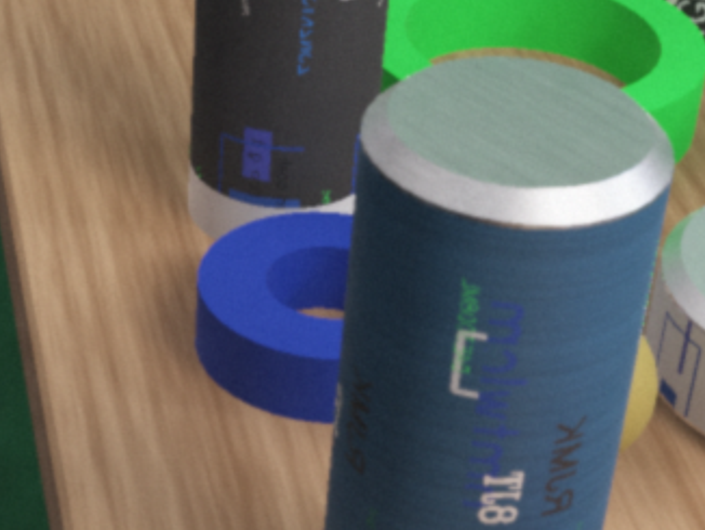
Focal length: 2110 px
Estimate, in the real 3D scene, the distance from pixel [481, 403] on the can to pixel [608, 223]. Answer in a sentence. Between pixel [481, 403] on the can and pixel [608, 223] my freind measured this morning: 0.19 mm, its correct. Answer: Roughly 39 mm. The 0.19 mm figure must have the wrong number or unit.
